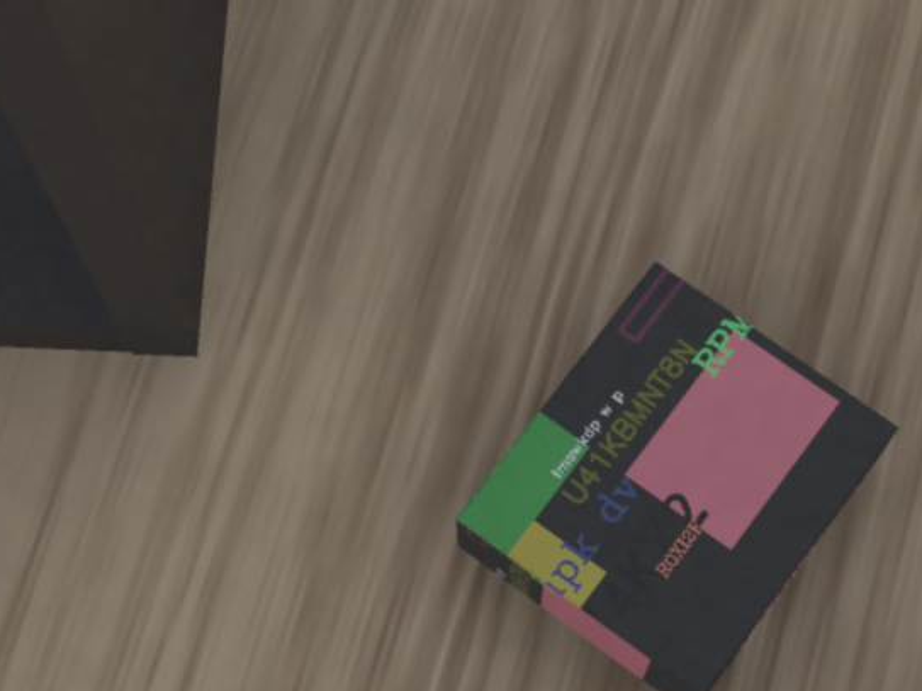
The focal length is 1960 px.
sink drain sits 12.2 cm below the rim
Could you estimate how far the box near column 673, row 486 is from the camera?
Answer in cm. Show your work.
Real size ≈ 7.1 cm
Opposite edges: (552, 396), (796, 572)
Size in the image = sqrt((796 - 552)^2 + (572 - 396)^2) = 301 px
Distance from the camera = focal length * real size / size in the image = 1960 * 7.1 / 301 = 46.2 cm
